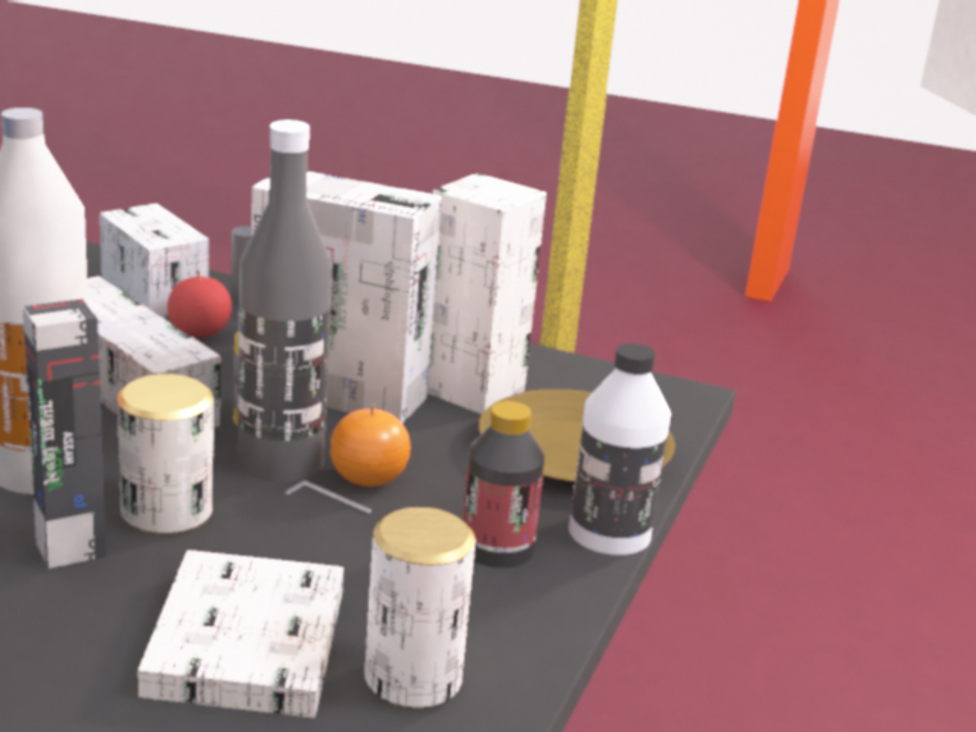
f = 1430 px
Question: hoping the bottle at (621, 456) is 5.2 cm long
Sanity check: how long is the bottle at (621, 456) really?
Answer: 17.1 cm.

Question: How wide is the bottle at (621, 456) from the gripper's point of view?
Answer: 6.4 cm.

